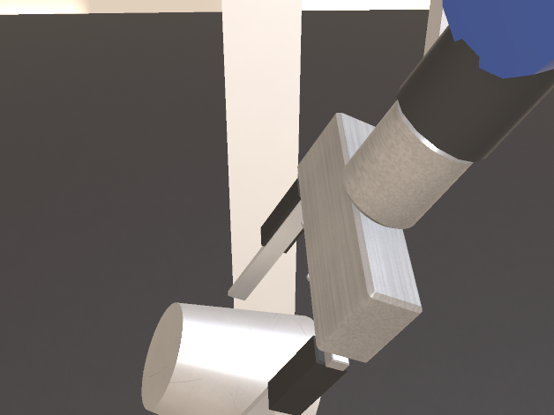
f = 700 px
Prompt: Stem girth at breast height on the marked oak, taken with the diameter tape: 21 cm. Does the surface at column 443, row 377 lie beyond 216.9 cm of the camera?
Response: No

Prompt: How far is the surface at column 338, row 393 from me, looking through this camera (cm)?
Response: 168.3 cm

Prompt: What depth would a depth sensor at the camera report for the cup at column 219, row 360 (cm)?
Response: 36.9 cm

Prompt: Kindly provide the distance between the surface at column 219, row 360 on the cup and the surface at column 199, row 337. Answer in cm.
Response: 1.6 cm

